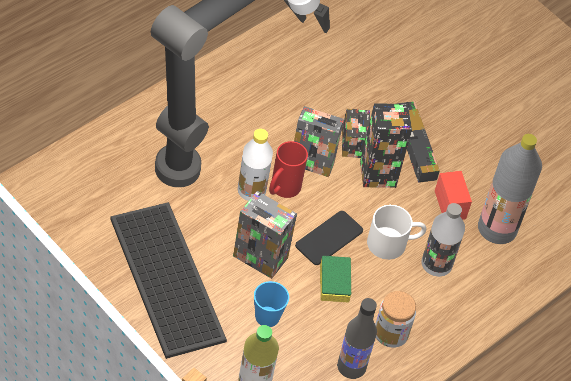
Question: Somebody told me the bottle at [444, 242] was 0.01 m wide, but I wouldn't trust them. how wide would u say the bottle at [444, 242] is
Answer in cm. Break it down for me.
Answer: Distance ~ 368.6 cm
Endpoints: (429, 234), (460, 244)
Size in pixels = sqrt((460 - 429)**2 + (244 - 234)**2) = 33 px
Focal length ~ 1780 px
Real size = distance * size in pixels / focal length = 368.6 * 33 / 1780 = 6.8 cm
